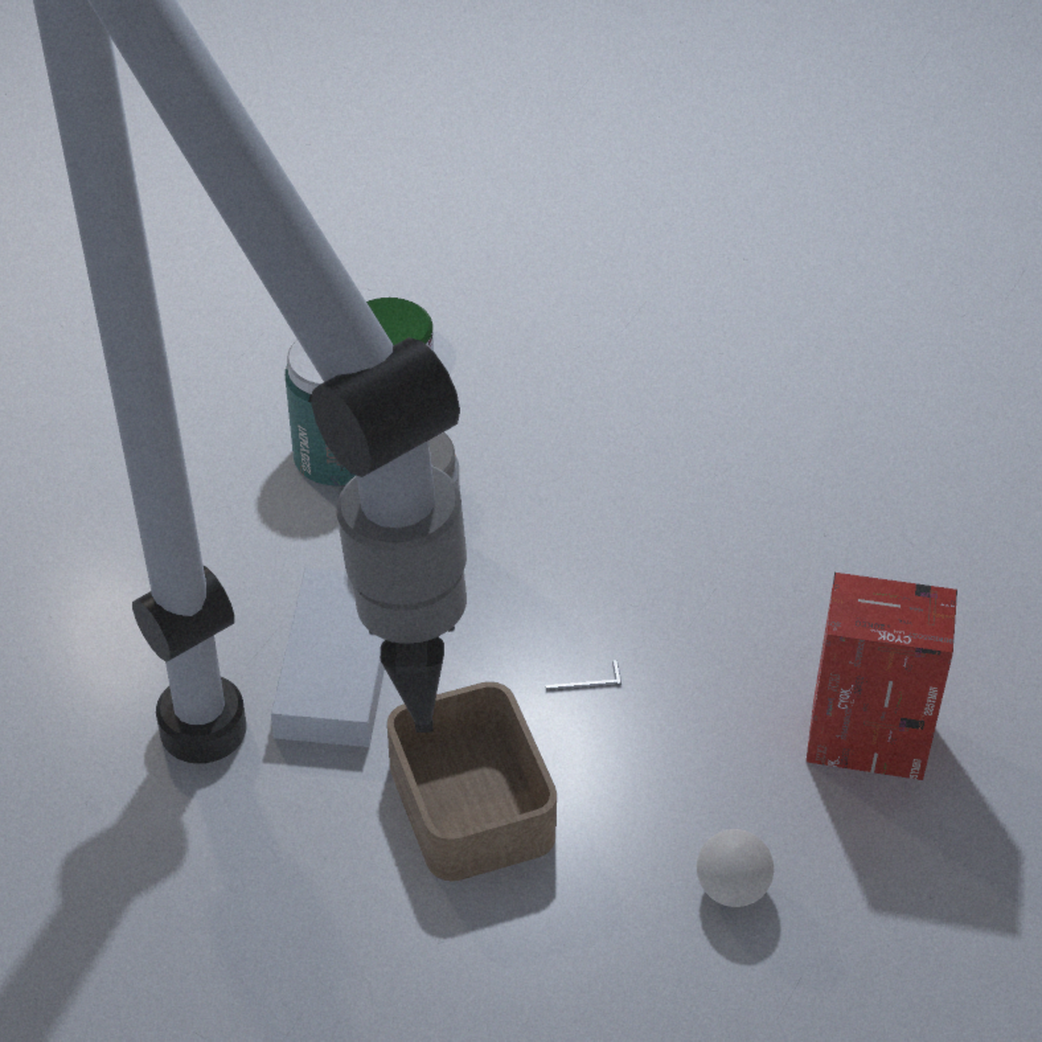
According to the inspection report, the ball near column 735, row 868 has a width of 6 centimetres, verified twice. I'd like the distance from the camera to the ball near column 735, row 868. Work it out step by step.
Physical span ≈ 6.0 cm, as given
Edges: (697, 868), (772, 868)
Apparent span = 772 - 697 = 75 px
Focal length ≈ 2160 px
Depth = focal length × physical span / apparent span = 2160 × 6.0 / 75 = 172.8 cm
